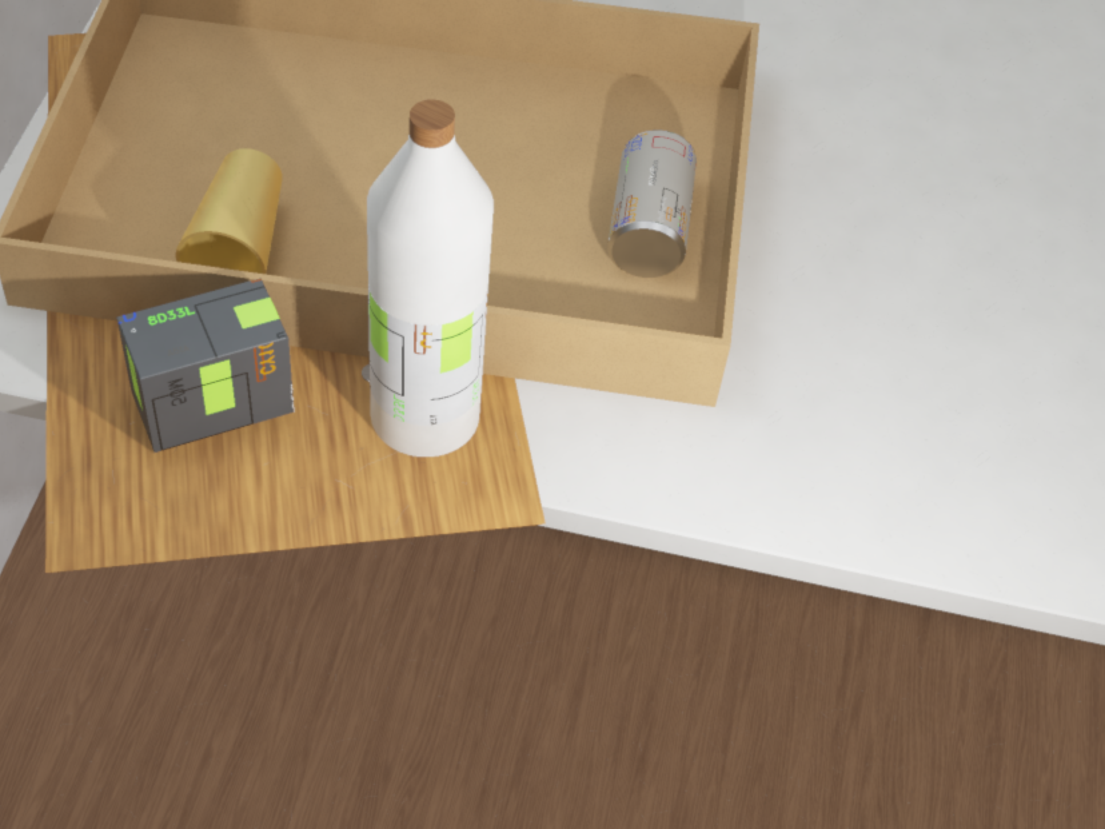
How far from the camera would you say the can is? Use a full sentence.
Relative to the camera, the can sits at a depth of 137.9 cm.
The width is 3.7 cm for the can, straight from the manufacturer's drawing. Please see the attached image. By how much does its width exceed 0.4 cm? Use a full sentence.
That would be 3.3 cm.
